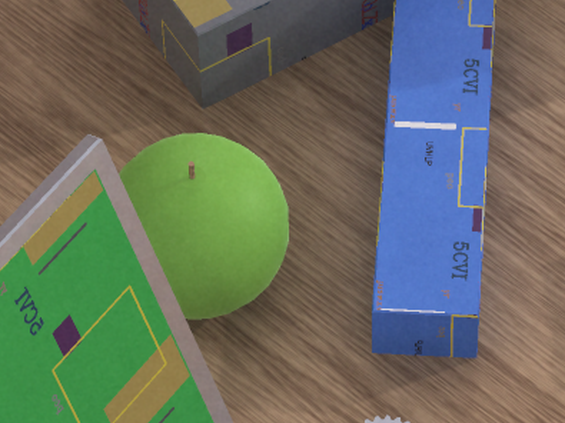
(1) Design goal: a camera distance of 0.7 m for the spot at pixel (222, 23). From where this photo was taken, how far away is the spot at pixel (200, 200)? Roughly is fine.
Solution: About 1.6 m.
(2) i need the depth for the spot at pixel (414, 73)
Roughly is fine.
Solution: It's roughly 1.7 m from the lens.
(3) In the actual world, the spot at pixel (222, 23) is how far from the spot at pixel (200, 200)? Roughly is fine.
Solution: Around 0.1 m, point to point.
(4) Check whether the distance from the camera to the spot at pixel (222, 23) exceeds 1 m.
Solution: Yep
